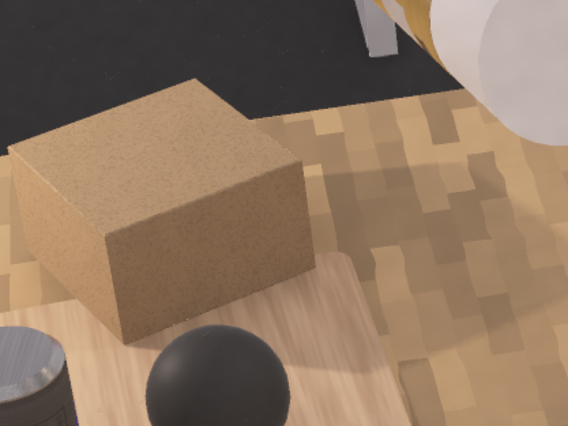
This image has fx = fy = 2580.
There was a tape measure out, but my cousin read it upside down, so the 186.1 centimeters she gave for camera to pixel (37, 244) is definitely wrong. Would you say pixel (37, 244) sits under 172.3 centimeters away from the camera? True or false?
True
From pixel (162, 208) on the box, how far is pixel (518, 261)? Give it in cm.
18.8 centimeters
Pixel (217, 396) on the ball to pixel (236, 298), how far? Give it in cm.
16.8 centimeters
